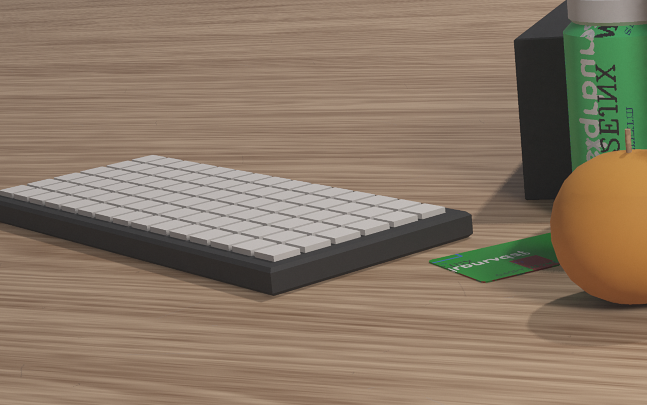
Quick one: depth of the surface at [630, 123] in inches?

34.1 inches, roughly.

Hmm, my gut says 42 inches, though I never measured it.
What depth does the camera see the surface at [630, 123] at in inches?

34.1 inches from the camera.

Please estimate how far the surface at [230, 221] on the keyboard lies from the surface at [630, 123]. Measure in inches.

About 8.4 inches, straight-line.

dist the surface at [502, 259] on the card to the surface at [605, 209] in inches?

Just about 5 inches.

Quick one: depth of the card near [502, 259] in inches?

Roughly 33.5 inches from the viewpoint.

